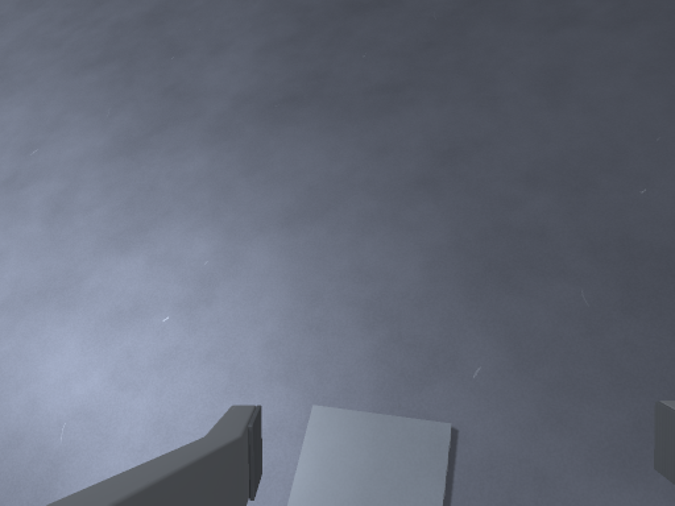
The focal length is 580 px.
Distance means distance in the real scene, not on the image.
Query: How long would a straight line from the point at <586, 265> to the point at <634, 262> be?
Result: Close to 1.7 centimetres.
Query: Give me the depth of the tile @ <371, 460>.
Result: Roughly 19.2 centimetres.
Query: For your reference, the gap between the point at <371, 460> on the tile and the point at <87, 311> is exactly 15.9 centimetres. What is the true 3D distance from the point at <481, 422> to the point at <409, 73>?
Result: It comes to 21 centimetres.
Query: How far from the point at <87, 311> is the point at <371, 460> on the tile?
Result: Straight line: 15.9 centimetres.
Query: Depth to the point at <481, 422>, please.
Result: 20.7 centimetres from the camera.
